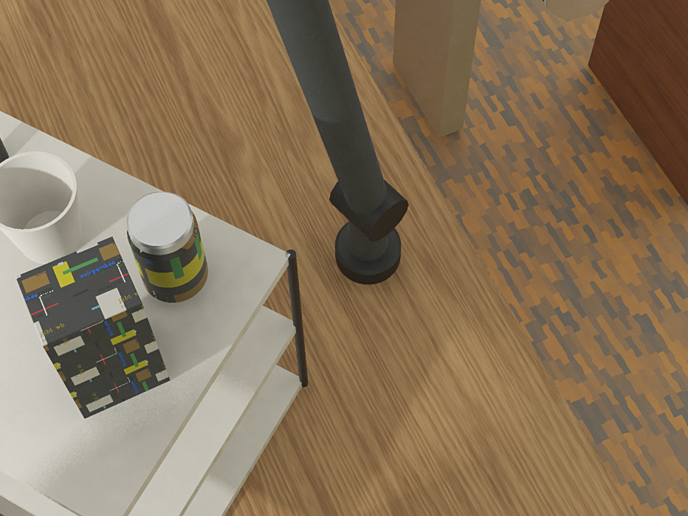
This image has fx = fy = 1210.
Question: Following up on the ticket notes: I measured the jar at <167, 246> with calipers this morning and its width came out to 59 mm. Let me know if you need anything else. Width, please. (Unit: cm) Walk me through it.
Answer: True size ≈ 5.9 cm (from the question)
So the width is 5.9 cm.
